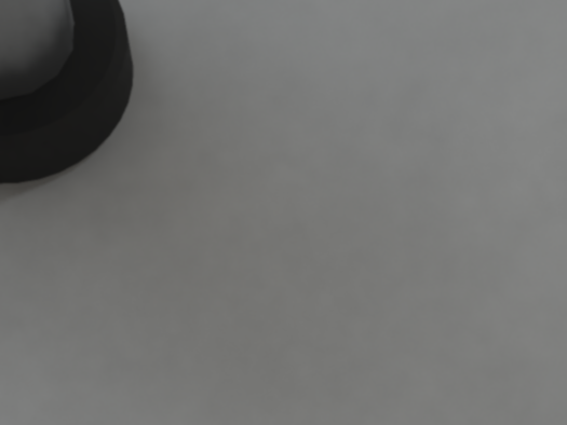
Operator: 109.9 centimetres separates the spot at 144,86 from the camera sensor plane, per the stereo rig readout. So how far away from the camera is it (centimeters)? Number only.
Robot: 109.9
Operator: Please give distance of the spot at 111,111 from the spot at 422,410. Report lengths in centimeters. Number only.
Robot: 17.6
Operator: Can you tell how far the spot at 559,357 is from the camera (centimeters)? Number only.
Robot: 103.2
